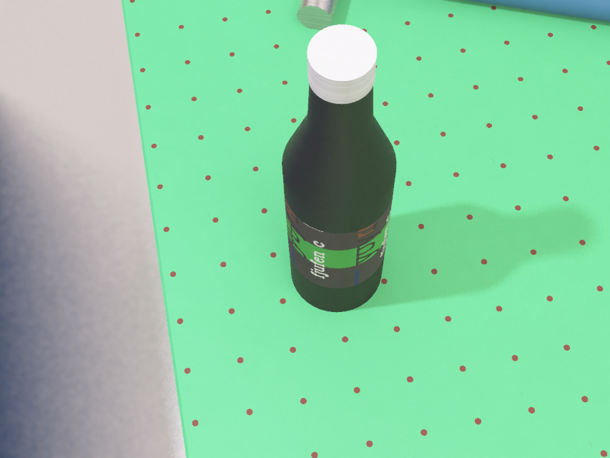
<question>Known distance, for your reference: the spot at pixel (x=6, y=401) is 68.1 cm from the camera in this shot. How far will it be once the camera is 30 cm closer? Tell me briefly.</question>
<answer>It works out to 38.1 cm.</answer>
